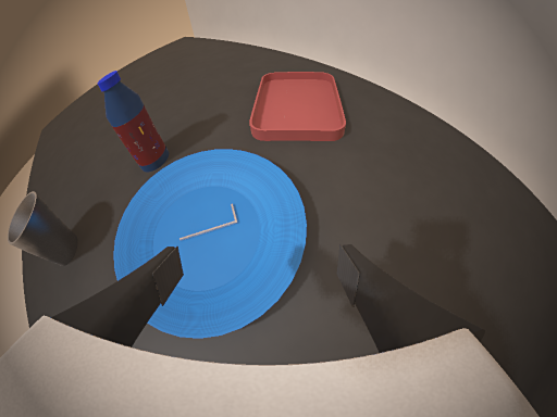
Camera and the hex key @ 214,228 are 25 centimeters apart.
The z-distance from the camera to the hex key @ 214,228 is 25 centimeters.
